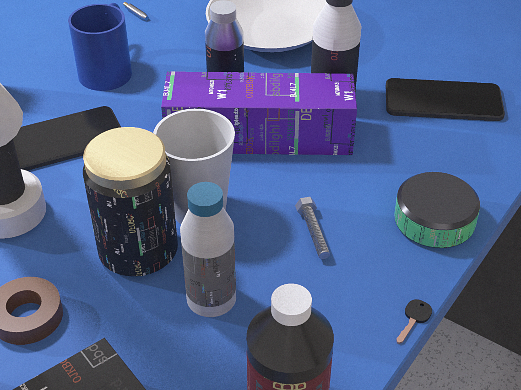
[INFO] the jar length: 0.145 meters.
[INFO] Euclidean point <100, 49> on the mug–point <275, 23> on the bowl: 0.26 meters.
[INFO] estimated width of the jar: 0.077 meters.
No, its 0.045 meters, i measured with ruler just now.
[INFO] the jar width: 0.045 meters.
